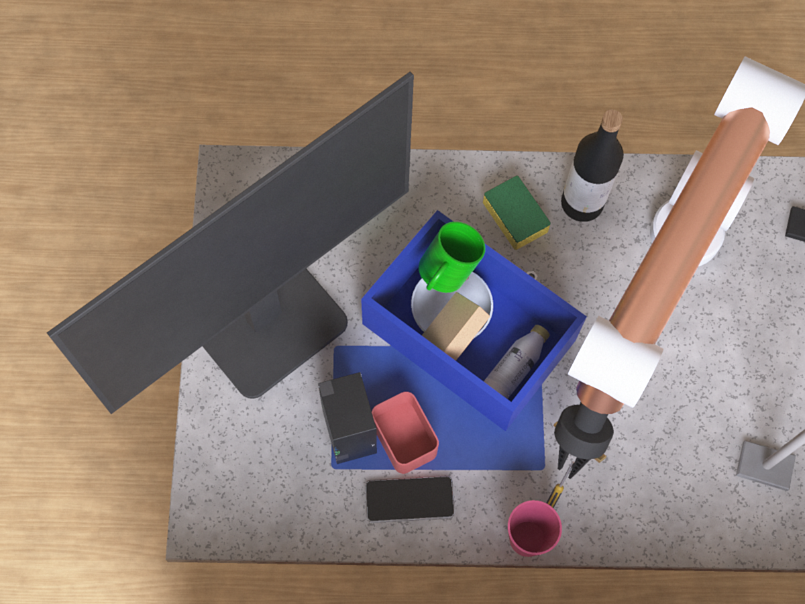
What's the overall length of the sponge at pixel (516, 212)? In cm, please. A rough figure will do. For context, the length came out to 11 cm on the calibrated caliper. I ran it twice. 11 cm
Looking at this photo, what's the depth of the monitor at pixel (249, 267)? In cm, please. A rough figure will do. about 169 cm
